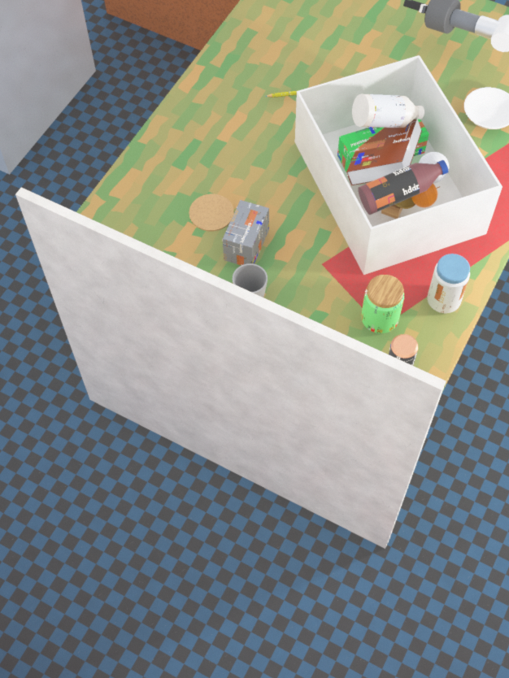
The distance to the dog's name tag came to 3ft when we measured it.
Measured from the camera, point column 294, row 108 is 8ft away.
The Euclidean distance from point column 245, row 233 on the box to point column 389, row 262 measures 1ft.
